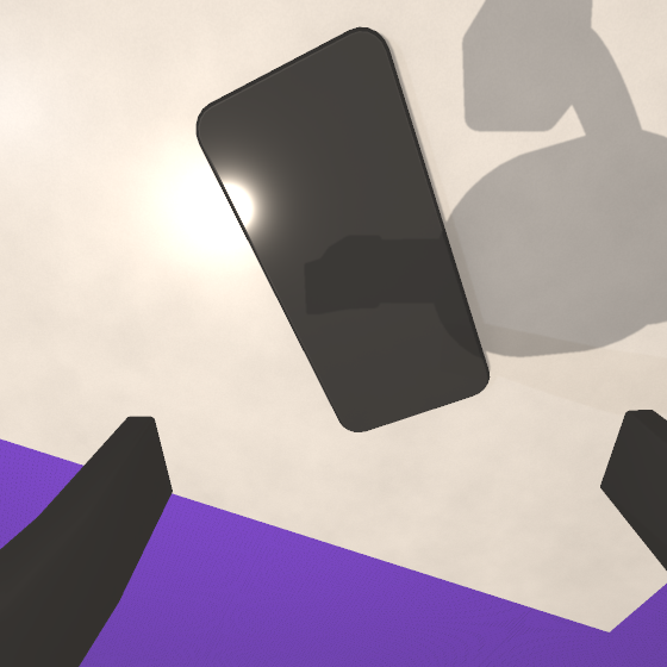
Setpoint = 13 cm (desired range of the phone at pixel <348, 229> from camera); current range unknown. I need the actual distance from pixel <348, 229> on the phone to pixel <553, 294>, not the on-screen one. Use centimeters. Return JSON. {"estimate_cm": 9.6}
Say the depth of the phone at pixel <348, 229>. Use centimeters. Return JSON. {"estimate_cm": 15.8}
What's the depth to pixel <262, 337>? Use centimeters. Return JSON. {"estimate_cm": 18.7}
